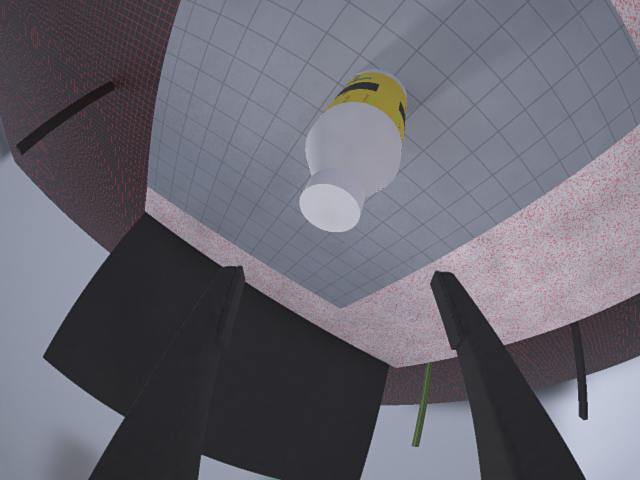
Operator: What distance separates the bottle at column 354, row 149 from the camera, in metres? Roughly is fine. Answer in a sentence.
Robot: The bottle at column 354, row 149 sits 0.14 metres from the camera.
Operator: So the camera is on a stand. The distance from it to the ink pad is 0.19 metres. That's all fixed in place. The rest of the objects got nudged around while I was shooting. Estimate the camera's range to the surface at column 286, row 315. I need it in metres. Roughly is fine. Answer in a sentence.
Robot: The surface at column 286, row 315 sits 0.66 metres from the camera.
